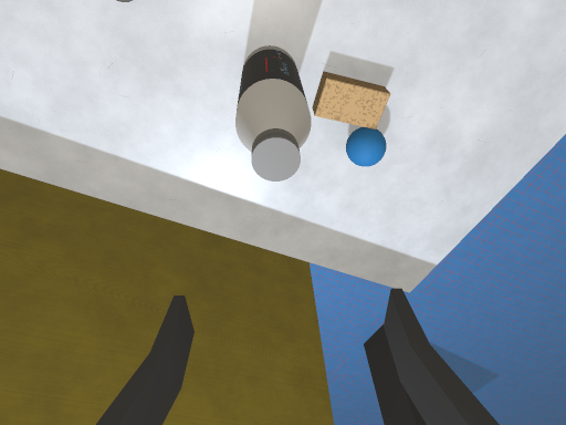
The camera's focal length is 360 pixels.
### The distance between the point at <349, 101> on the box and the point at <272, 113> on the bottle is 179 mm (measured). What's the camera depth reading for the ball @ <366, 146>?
437 mm.

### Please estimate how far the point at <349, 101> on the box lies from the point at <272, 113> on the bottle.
No need to estimate: it's 179 mm.

